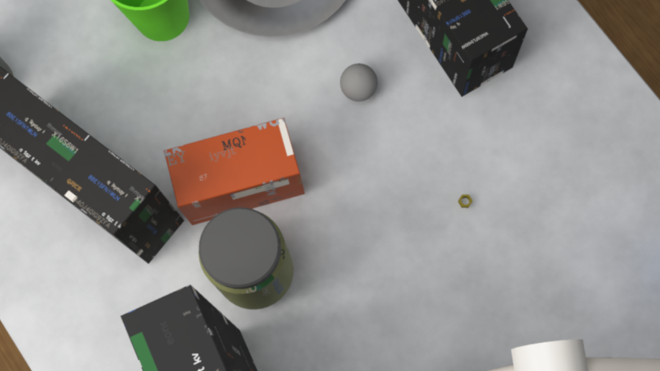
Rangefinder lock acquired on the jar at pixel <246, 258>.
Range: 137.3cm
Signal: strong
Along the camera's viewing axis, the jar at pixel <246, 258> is 137.3cm out.
